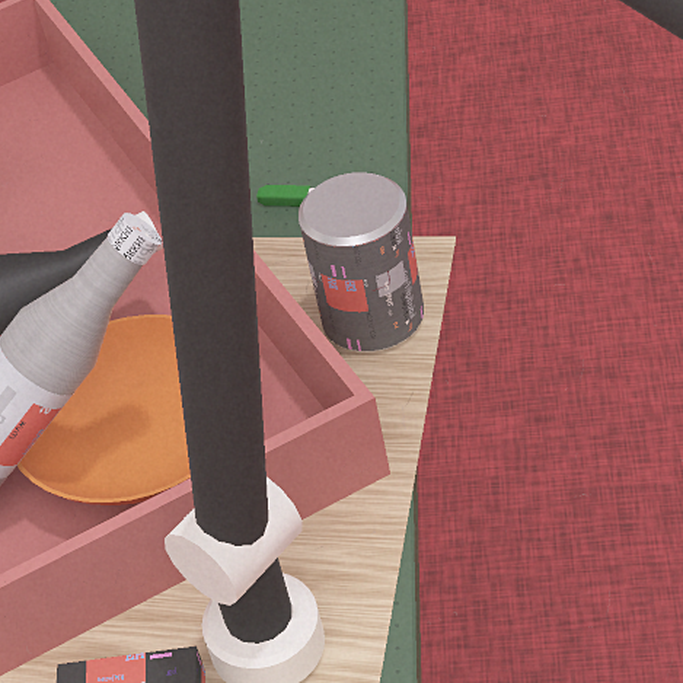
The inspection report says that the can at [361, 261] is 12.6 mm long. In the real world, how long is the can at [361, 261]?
That 12.6 mm doesn't fit this picture. I'd estimate 12.6 cm.
